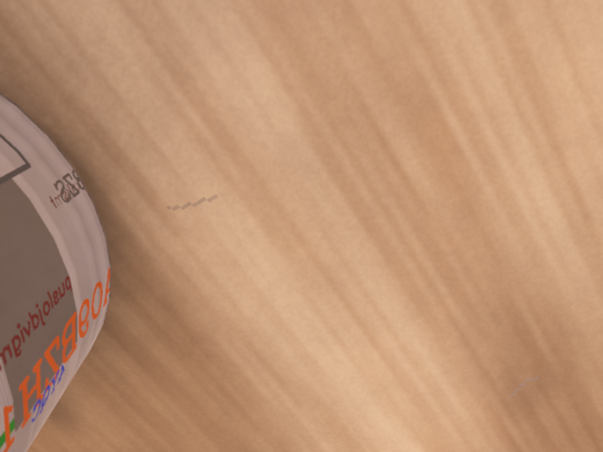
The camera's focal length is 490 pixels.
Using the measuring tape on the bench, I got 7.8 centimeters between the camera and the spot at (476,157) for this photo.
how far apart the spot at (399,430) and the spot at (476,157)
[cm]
Approximately 5.8 centimeters.

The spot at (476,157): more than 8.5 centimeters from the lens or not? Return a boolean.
False

